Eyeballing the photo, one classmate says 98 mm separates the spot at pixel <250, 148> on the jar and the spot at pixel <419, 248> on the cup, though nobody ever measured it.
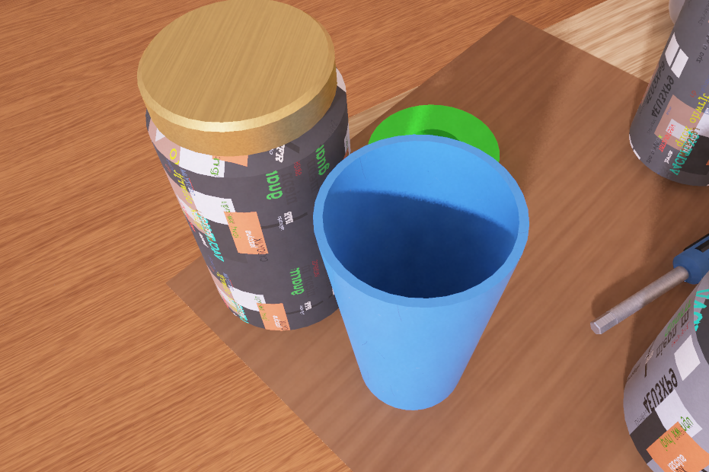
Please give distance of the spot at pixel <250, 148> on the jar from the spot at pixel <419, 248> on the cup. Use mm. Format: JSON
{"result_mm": 91}
